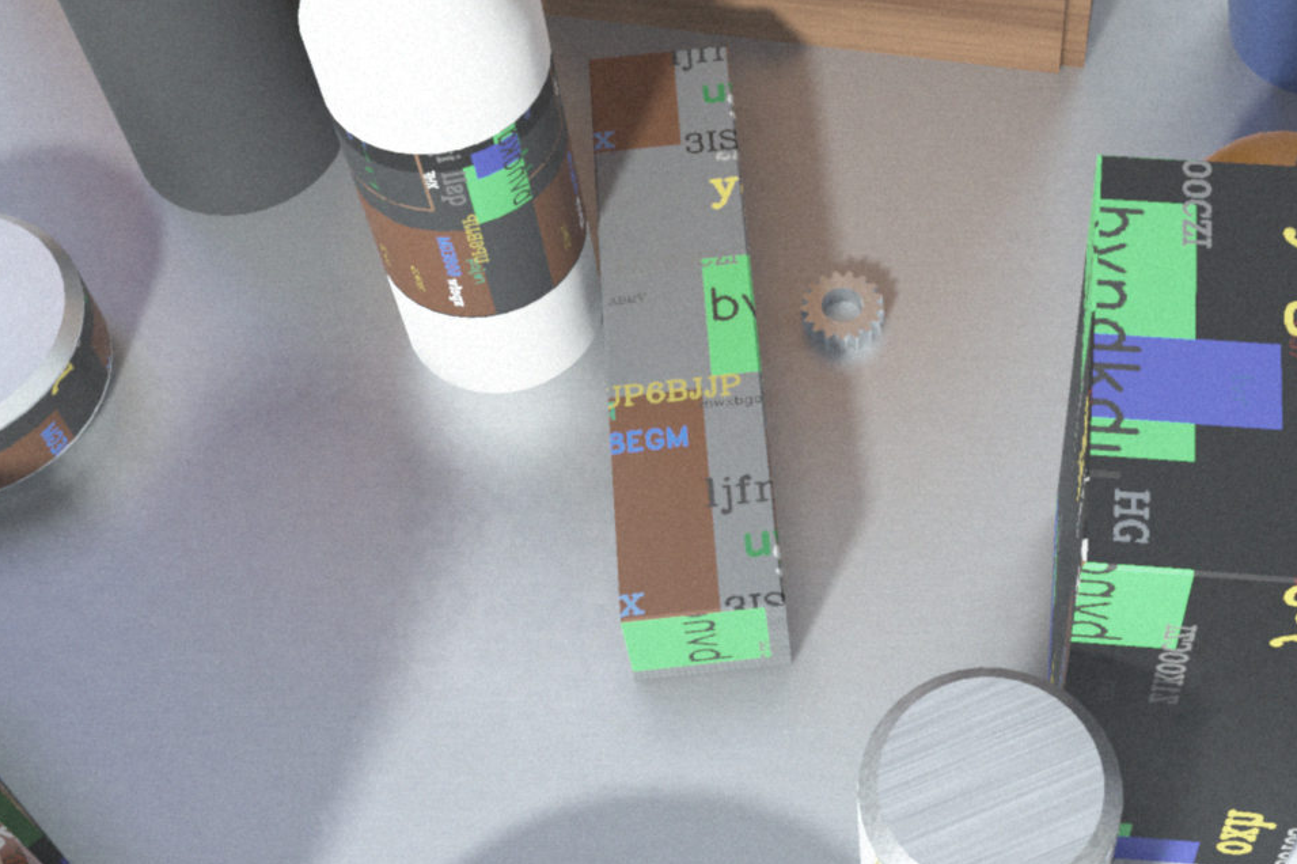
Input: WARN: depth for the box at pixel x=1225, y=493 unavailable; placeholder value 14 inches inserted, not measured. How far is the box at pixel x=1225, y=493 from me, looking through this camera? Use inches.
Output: About 16.9 inches.
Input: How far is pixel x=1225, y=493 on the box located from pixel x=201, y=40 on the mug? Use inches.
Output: About 13.3 inches.
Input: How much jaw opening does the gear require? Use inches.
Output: Approximately 1 inch.
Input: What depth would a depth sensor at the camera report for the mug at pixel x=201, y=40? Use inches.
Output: 24.2 inches or so.
